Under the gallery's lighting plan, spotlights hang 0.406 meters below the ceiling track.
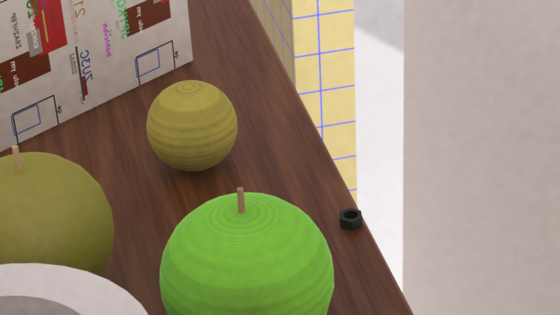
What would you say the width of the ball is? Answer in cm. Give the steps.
Depth ≈ 58.9 cm
Edges: (159, 93), (223, 157)
Span in the image = √((223 − 159)² + (157 − 93)²) = 91 px
Focal length ≈ 1270 px
Actual span = depth × span in the image / focal length = 58.9 × 91 / 1270 = 4.2 cm
